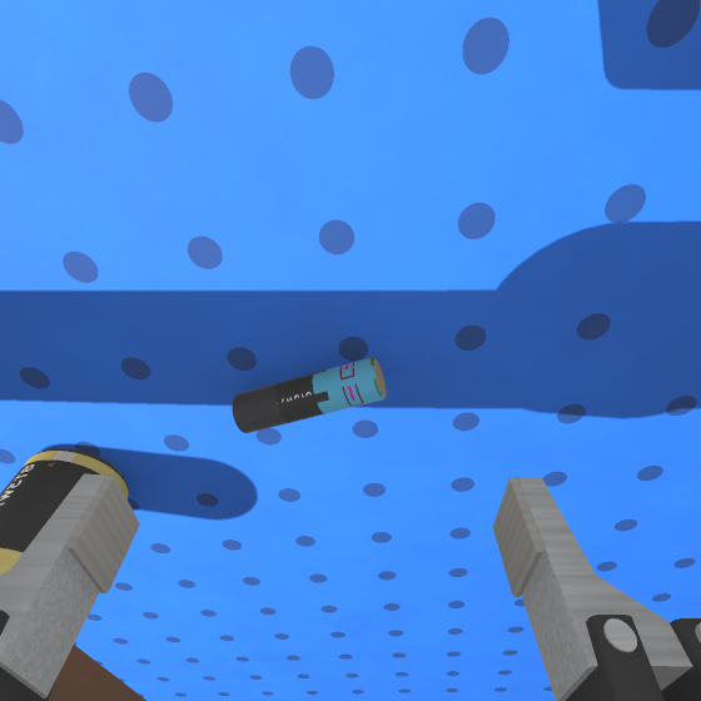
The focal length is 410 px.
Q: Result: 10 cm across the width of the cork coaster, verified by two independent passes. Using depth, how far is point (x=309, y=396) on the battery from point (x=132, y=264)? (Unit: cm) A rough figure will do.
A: approx. 8 cm
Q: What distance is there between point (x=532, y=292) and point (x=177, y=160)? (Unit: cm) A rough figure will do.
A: approx. 13 cm
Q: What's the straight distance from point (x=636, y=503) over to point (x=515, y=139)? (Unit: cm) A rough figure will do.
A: approx. 22 cm
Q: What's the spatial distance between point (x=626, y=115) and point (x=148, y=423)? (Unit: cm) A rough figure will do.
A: approx. 23 cm
